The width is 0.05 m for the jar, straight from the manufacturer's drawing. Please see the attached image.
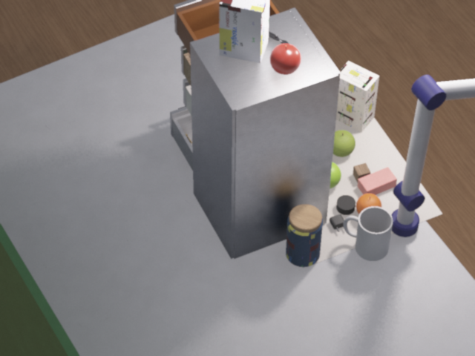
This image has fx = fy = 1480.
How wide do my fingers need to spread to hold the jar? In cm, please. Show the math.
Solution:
Actual size ≈ 5.0 cm (as stated)
Answer: 5.0 cm
